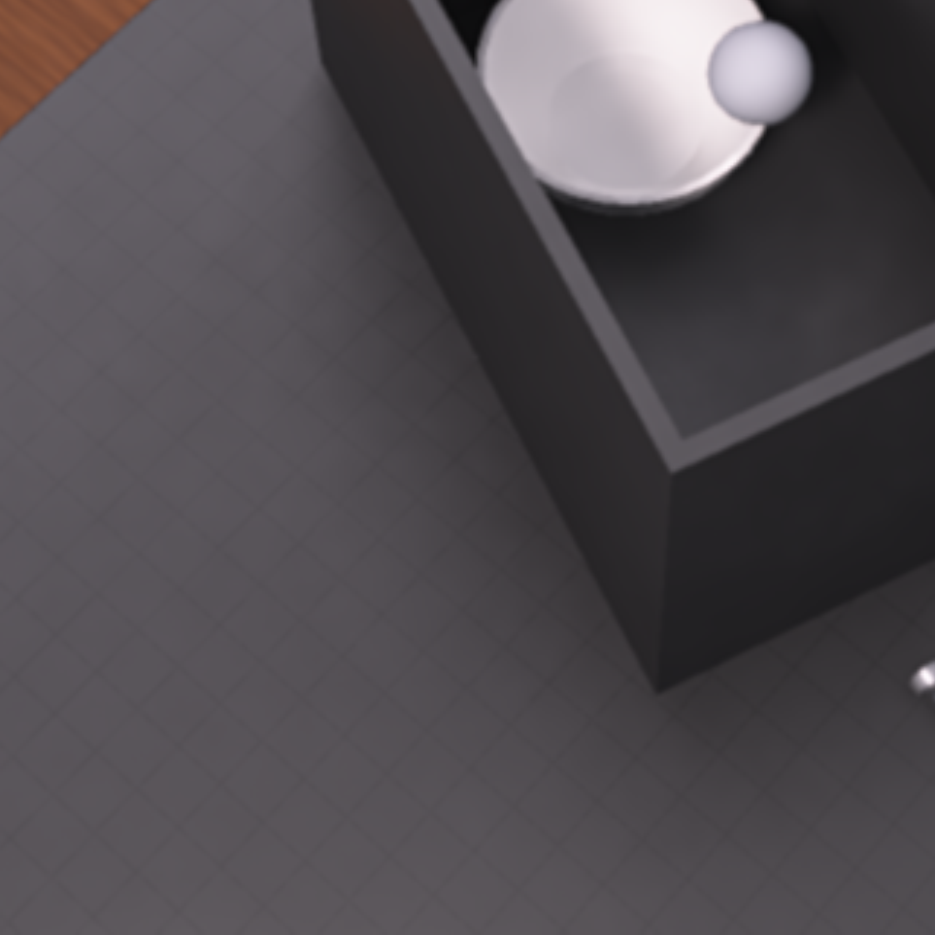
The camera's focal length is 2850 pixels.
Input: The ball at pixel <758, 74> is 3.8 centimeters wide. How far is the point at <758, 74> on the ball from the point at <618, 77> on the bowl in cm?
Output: 10.1 centimeters
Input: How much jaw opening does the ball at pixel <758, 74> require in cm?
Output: 3.8 centimeters
